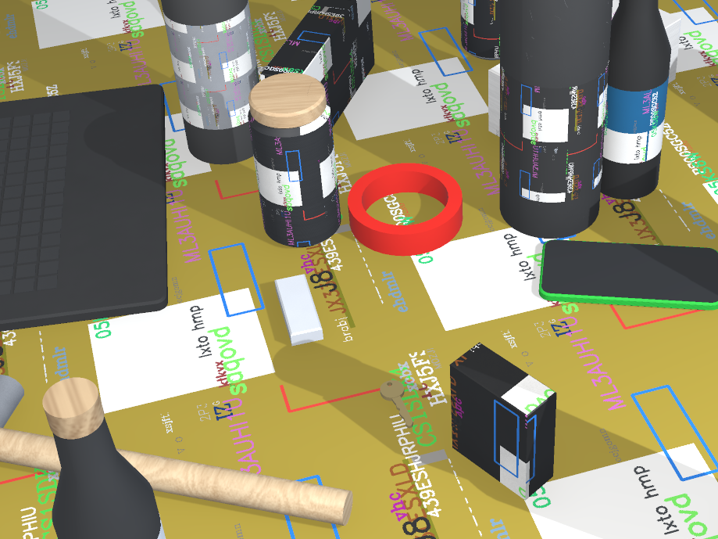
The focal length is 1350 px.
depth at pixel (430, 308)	110.9 centimeters
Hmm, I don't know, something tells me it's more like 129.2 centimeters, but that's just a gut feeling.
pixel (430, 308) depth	110.9 centimeters
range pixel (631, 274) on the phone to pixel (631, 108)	14.2 centimeters
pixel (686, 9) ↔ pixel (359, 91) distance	37 centimeters
